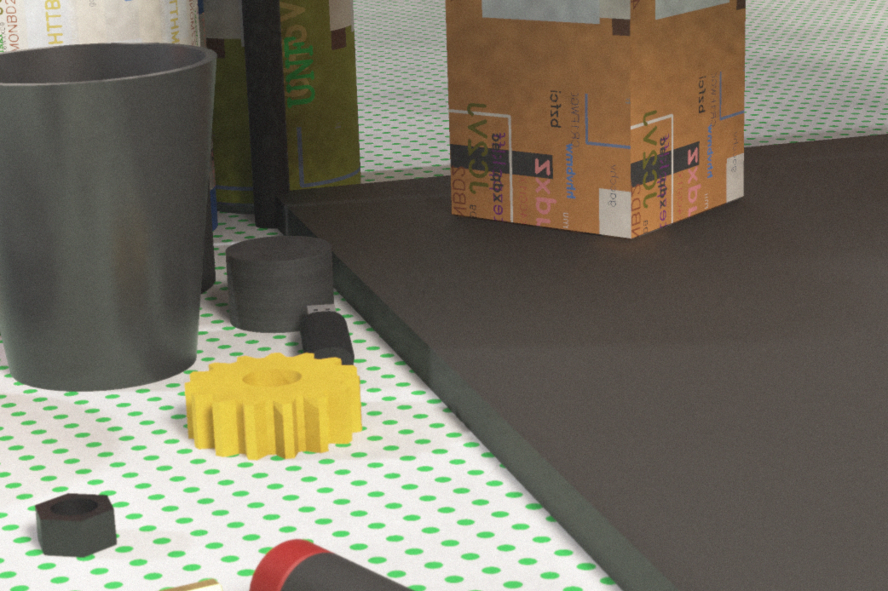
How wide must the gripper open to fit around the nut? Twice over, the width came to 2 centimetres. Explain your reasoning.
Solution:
Real span ≈ 2.0 cm (your figure)
So the width is 2.0 cm.
